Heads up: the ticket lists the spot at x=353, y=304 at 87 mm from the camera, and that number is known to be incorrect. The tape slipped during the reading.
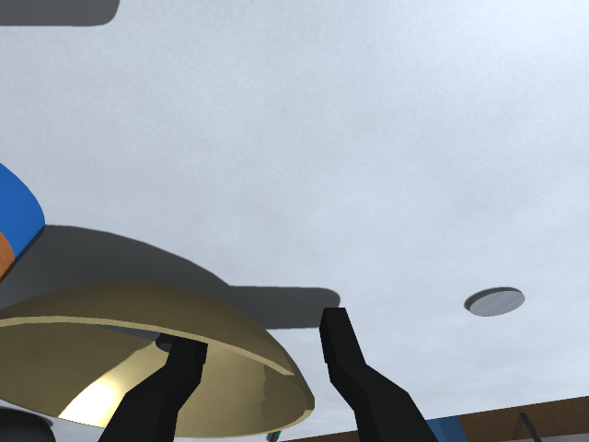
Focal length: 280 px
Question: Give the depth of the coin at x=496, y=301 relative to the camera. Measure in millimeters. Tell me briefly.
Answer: The depth is 121 mm.

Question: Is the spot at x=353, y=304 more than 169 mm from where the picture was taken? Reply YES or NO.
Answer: NO

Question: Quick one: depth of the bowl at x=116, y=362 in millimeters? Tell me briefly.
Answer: The bowl at x=116, y=362 sits about 137 mm away.

